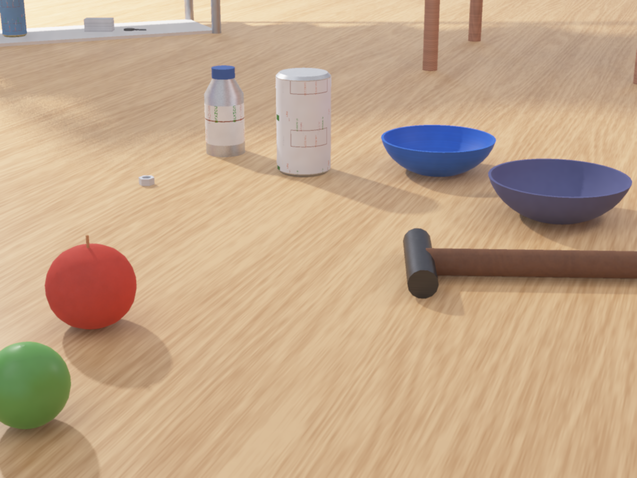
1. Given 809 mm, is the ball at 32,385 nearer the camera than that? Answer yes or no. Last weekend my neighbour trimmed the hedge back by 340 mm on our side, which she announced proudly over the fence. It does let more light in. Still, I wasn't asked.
Yes
